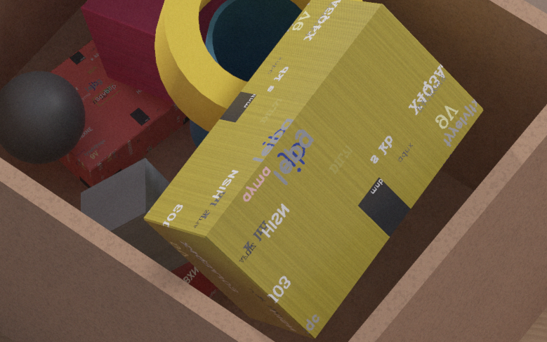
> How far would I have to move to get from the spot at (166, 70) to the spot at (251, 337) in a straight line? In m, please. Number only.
0.2
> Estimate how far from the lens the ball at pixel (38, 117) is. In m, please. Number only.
1.66
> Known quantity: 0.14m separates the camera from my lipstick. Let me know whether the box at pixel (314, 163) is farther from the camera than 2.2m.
no
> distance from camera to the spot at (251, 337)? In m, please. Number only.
1.43
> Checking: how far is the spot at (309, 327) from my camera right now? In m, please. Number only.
1.46
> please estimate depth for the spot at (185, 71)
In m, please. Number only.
1.53
